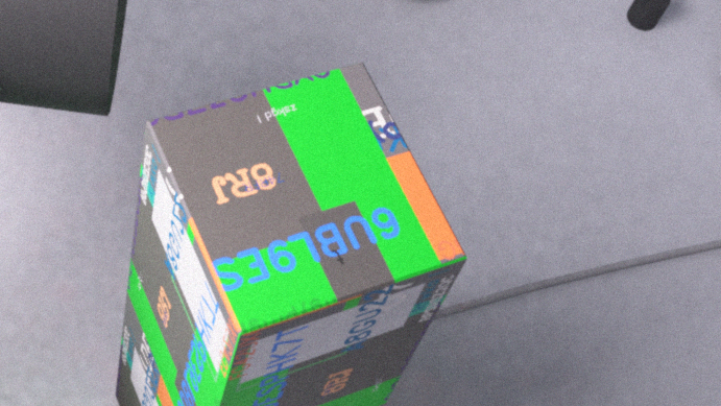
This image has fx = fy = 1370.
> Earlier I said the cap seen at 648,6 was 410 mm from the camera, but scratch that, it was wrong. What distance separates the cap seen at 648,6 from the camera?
738 mm
